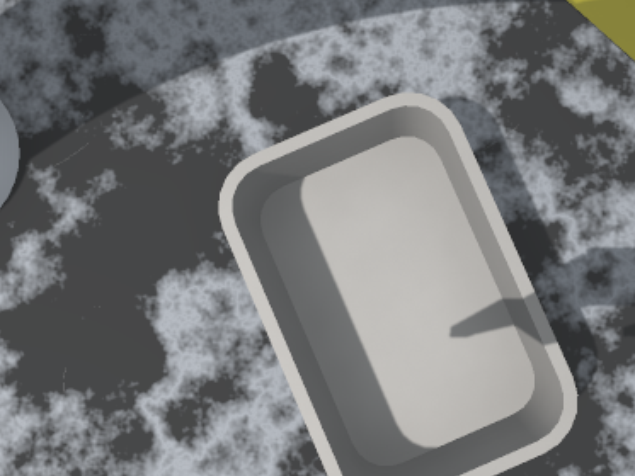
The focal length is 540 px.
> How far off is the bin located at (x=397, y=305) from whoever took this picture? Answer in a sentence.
Along the camera's viewing axis, the bin located at (x=397, y=305) is 272 millimeters out.
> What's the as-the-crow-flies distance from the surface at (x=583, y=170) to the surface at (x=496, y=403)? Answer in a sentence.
The distance from the surface at (x=583, y=170) to the surface at (x=496, y=403) is 128 millimeters.
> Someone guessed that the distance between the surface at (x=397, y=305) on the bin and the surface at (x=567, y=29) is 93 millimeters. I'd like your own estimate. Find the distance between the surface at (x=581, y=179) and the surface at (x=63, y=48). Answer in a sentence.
A straight line from the surface at (x=581, y=179) to the surface at (x=63, y=48) would be 279 millimeters long.
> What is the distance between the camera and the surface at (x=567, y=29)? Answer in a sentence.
Relative to the camera, the surface at (x=567, y=29) sits at a depth of 275 millimeters.
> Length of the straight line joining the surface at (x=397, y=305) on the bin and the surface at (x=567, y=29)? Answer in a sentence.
The straight-line distance between the surface at (x=397, y=305) on the bin and the surface at (x=567, y=29) is 169 millimeters.
